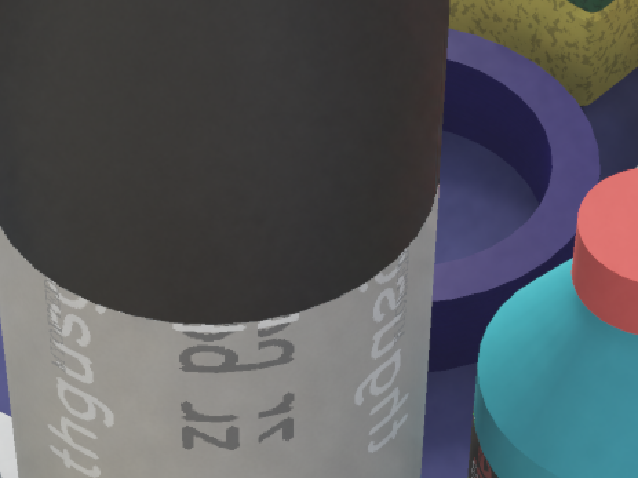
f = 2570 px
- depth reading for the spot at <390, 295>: 41.9 centimeters.
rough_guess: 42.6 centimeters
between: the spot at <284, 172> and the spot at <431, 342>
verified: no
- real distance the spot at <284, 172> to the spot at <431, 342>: 21.4 centimeters.
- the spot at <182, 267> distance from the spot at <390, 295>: 4.1 centimeters.
